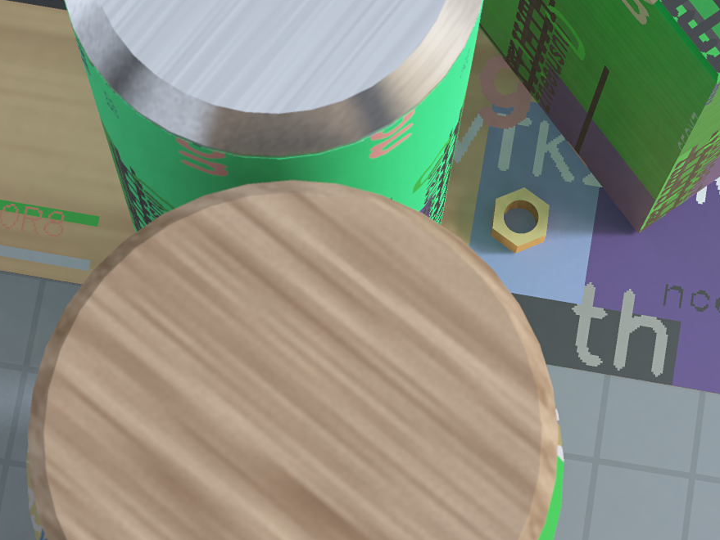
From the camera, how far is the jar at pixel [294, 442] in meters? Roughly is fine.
around 0.24 meters
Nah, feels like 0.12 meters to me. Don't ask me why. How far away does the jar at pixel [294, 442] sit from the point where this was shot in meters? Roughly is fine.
around 0.24 meters
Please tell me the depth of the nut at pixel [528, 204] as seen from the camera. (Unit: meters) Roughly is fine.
around 0.4 meters
